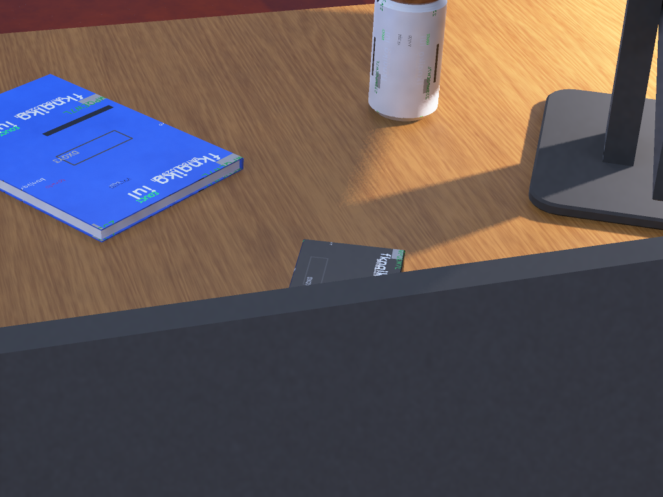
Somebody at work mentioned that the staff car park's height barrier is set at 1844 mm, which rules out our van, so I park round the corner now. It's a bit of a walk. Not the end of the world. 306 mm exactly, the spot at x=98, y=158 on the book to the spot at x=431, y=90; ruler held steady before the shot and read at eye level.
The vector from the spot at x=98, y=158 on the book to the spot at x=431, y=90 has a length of 306 mm.
